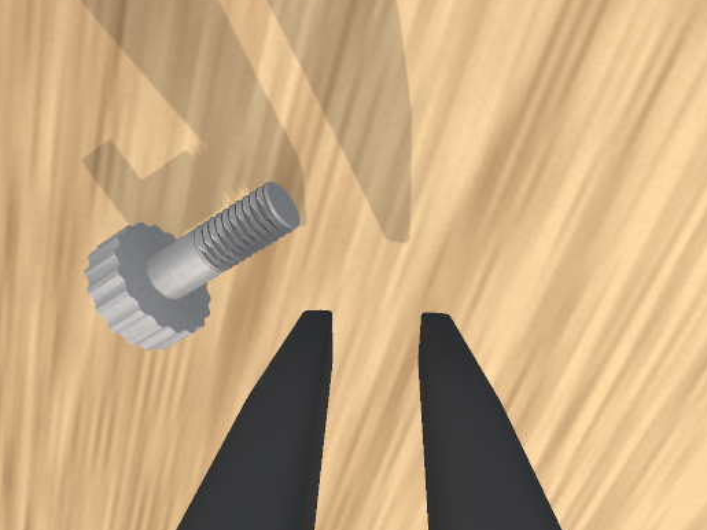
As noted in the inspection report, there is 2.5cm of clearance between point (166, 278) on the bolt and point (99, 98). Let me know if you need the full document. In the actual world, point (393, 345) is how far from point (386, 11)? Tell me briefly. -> It comes to 4.4cm.
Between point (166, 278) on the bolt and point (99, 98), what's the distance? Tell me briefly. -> 2.5cm, as you mentioned.
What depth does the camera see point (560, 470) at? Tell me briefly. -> The depth is 9.3cm.
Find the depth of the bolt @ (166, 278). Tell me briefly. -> The depth is 7.7cm.
